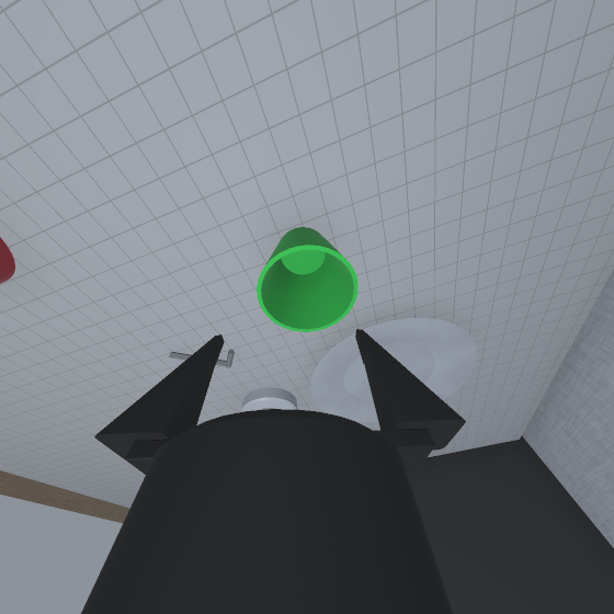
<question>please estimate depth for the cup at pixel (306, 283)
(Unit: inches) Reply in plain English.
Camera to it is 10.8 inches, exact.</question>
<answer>The answer is 10.8 inches.</answer>
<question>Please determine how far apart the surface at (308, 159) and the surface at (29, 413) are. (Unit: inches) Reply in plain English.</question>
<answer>It comes to 27.5 inches.</answer>
